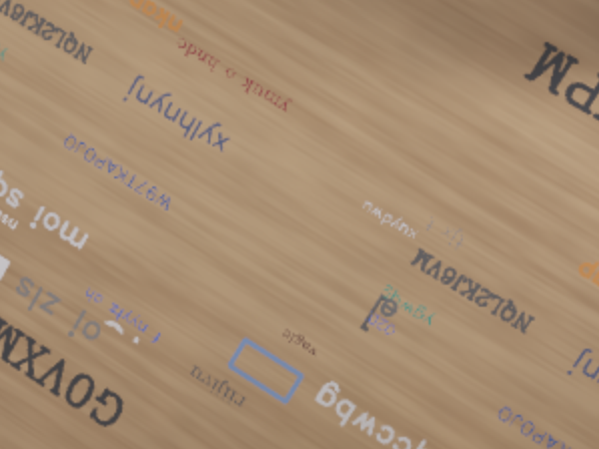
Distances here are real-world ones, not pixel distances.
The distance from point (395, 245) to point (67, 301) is 0.1 m.
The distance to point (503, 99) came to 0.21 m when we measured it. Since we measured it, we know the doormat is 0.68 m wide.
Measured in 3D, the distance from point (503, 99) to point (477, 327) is 0.07 m.
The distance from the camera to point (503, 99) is 0.21 m.
